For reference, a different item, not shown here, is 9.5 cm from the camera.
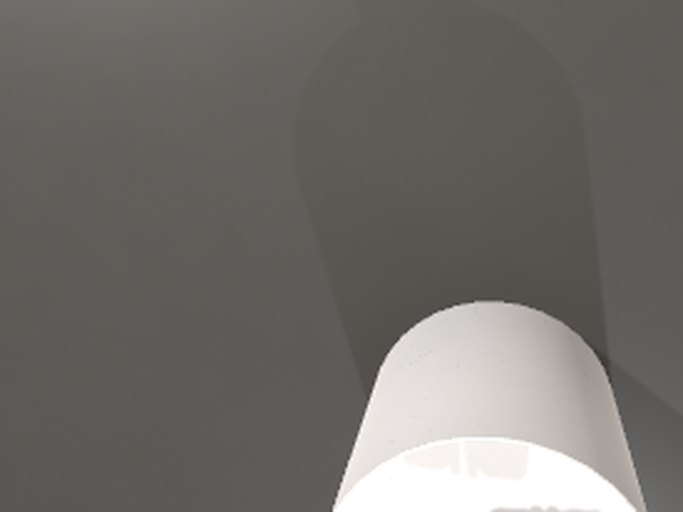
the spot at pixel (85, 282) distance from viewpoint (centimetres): 18.8
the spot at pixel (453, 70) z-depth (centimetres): 15.7
